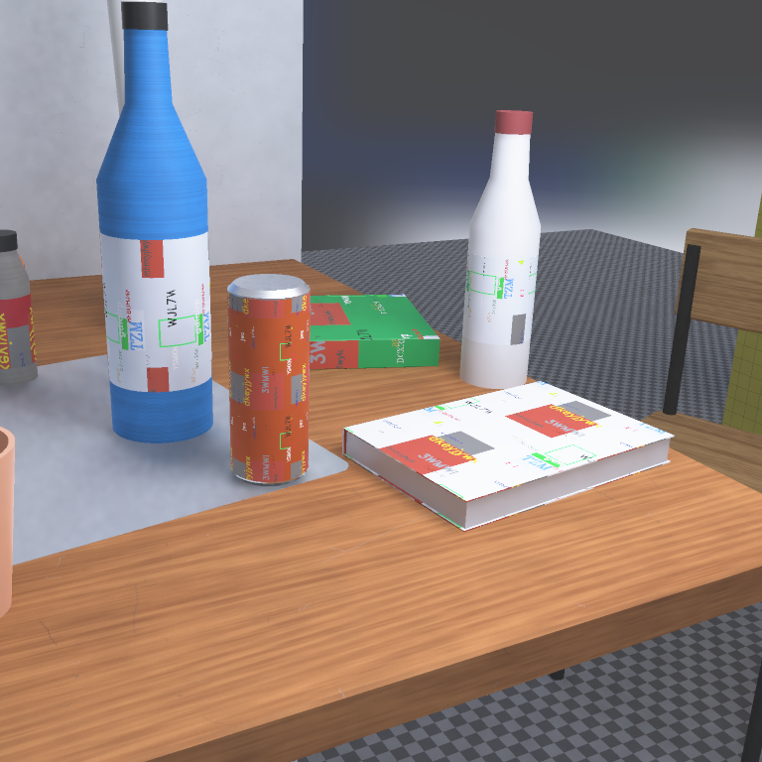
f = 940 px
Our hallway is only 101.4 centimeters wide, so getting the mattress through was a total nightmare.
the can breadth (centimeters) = 5.1
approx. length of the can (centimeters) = 13.9
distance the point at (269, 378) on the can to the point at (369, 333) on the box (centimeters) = 28.2
